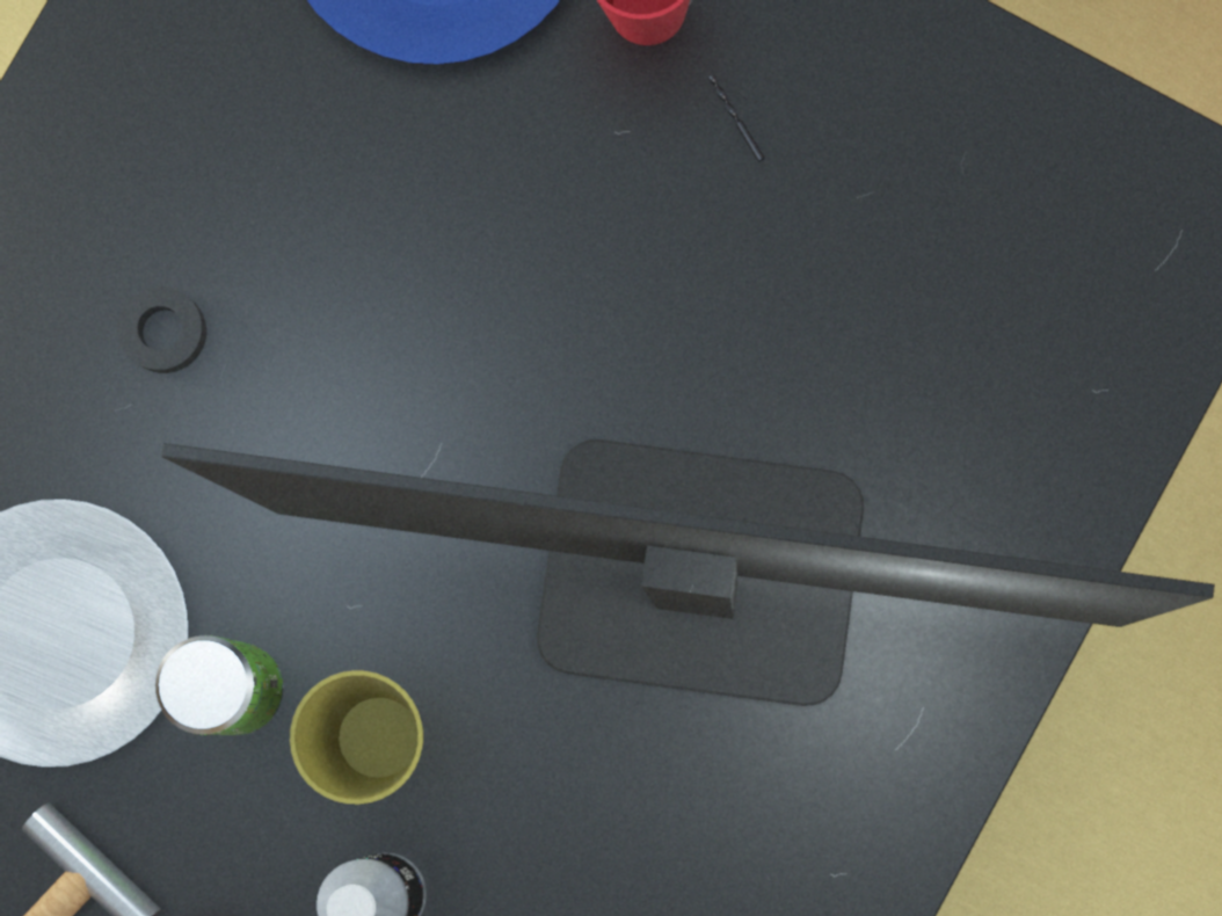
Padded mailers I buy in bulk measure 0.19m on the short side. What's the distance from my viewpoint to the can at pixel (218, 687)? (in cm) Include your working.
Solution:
Physical span: about 6.4 cm
Edge pixels: (219, 638), (219, 734)
Span in pixels = 734 - 638 = 96 px
Focal length: about 2610 px
Depth = focal length * physical span / span in pixels = 2610 * 6.4 / 96 = 174.0 cm
